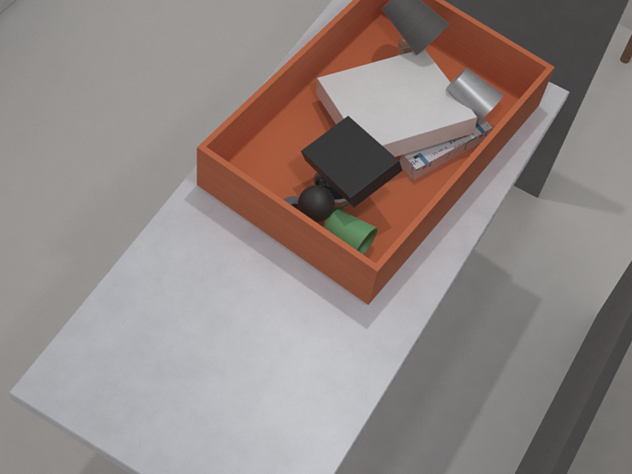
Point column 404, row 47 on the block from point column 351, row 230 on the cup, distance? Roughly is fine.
0.5 meters.
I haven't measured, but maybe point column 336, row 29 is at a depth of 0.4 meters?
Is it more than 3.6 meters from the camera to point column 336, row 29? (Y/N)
N.
